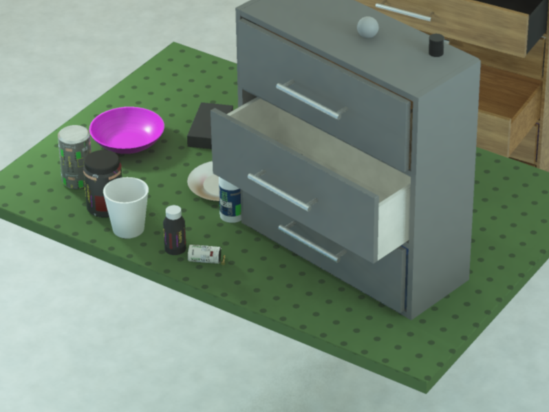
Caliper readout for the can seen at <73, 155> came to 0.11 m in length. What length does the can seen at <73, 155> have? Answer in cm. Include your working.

Real span ≈ 11.0 cm, as given
No estimate is needed, so the answer is 11.0 cm.
